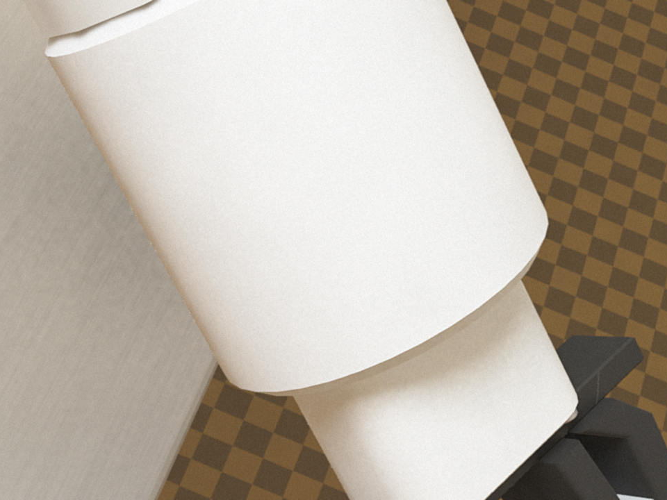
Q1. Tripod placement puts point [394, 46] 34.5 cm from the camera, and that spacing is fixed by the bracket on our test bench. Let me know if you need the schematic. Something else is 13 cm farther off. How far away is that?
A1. 47.5 cm

